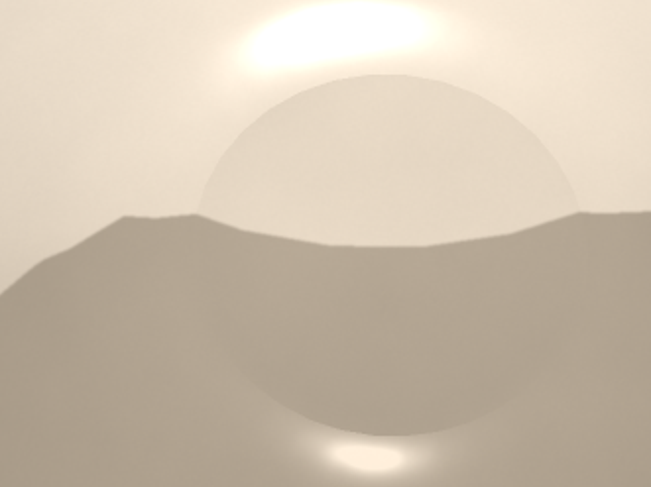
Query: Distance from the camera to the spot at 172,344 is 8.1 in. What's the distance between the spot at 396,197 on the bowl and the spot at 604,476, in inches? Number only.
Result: 2.8
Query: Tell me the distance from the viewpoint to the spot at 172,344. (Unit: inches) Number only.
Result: 8.1
